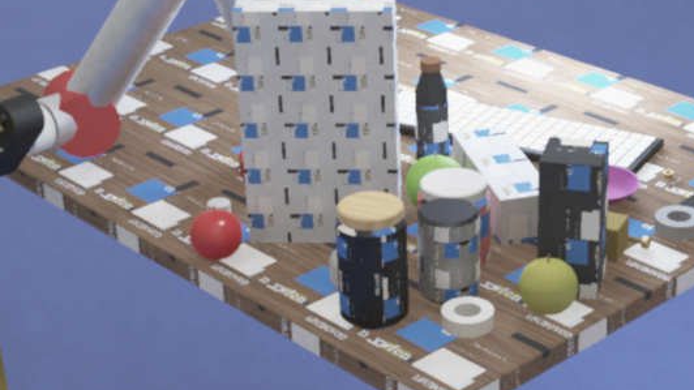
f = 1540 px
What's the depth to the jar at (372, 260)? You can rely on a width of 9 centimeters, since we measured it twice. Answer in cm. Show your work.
Actual size ≈ 9.0 cm (from the question)
Opposite edges: (336, 262), (407, 259)
Size in the image = √((407 - 336)² + (262 - 259)²) = 71 px
Distance = focal length × actual size / size in the image = 1540 × 9.0 / 71 = 195.2 cm
